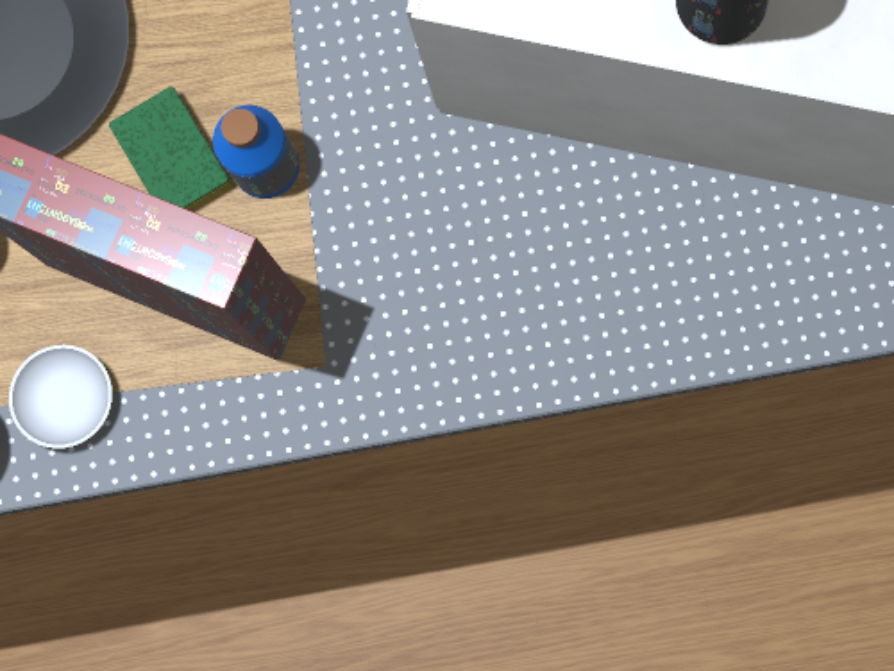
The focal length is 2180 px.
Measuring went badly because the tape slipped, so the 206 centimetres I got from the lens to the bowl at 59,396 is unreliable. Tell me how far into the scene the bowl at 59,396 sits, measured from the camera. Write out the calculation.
Actual size ~ 8.7 cm
Edges: (9, 397), (111, 397)
Size in the image = 111 - 9 = 102 px
Depth = focal length * actual size / size in the image = 2180 * 8.7 / 102 = 185.9 cm
